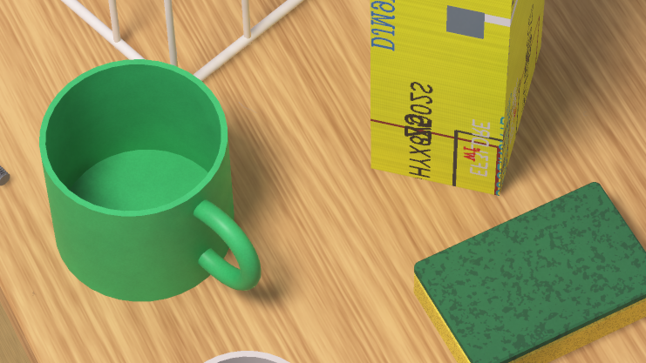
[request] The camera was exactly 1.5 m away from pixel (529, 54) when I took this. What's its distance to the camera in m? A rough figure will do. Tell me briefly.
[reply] 1.5 m.
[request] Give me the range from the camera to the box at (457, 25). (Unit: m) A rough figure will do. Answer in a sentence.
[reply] It's 1.4 m away.
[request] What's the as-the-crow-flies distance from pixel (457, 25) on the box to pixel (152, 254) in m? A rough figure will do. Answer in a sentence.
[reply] It comes to 0.2 m.
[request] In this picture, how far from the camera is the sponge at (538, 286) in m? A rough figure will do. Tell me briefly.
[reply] 1.4 m.
